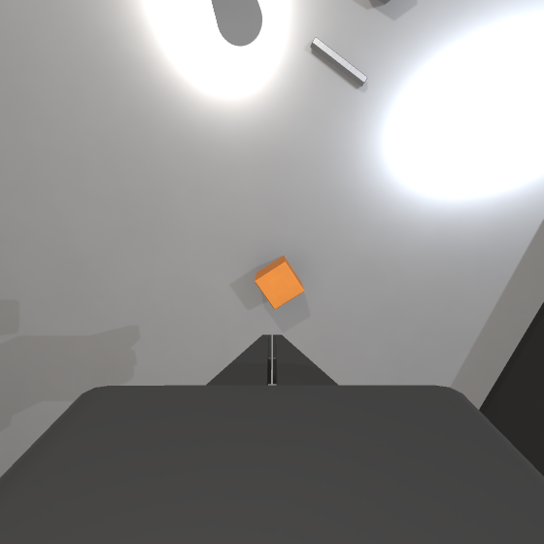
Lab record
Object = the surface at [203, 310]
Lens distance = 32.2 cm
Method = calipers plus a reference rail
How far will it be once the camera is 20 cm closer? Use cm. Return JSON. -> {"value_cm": 12.2}
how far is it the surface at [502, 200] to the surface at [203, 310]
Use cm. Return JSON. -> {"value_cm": 34.6}
